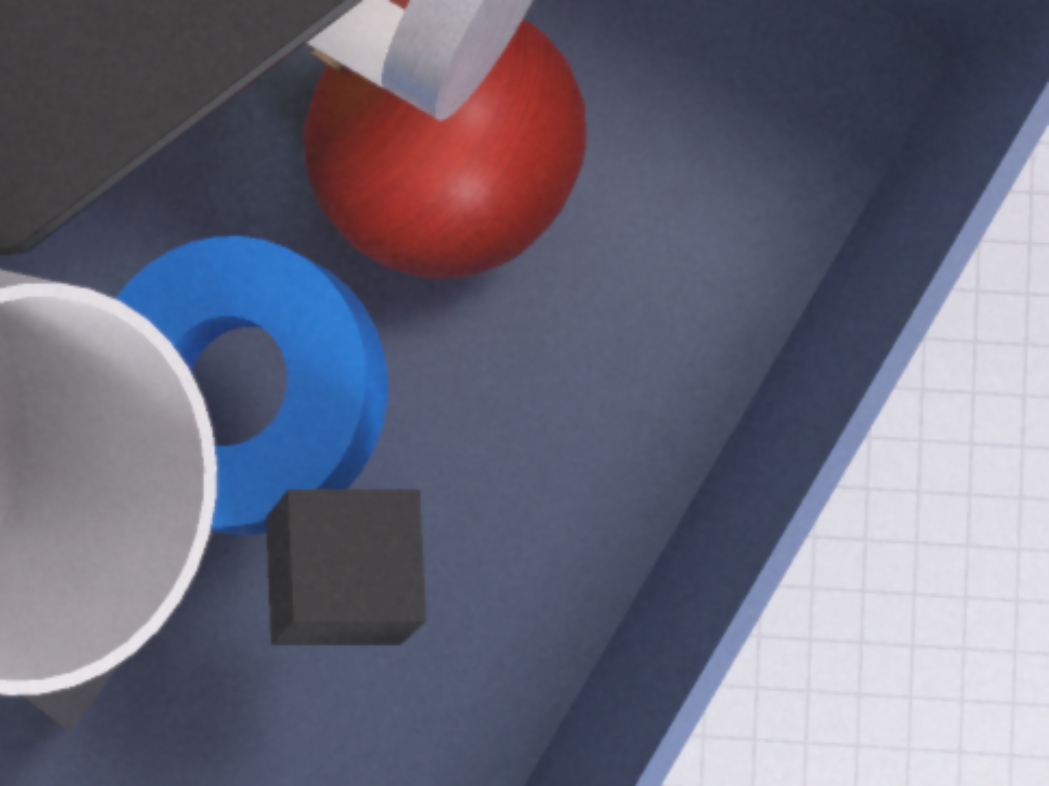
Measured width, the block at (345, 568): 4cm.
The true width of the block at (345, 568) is 4cm.
